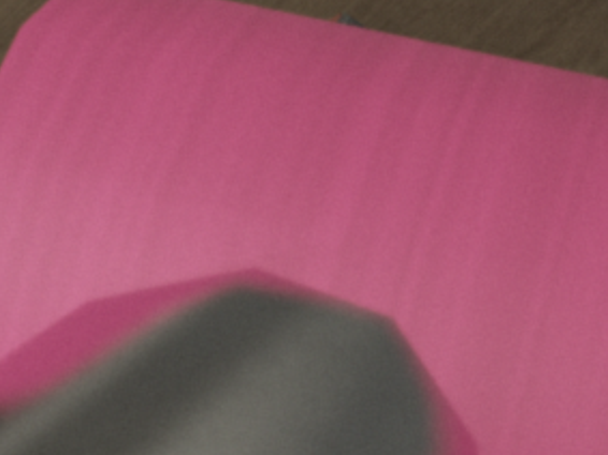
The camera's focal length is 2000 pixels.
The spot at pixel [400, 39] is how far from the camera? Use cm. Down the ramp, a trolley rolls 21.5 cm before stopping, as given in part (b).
28.9
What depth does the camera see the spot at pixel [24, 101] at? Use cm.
26.9
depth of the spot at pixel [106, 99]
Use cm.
26.9
